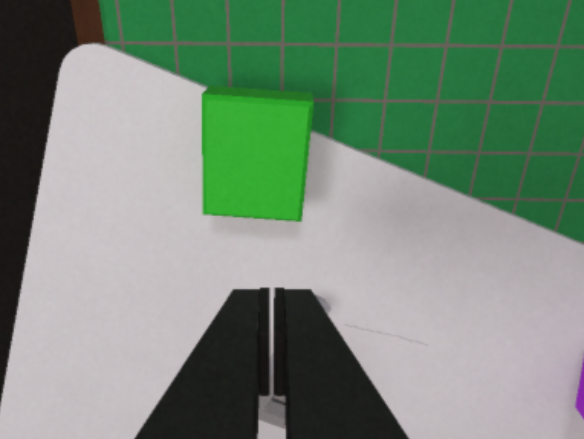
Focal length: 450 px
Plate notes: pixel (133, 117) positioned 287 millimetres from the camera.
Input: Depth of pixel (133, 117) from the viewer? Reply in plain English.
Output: Pixel (133, 117) sits 287 millimetres from the camera.
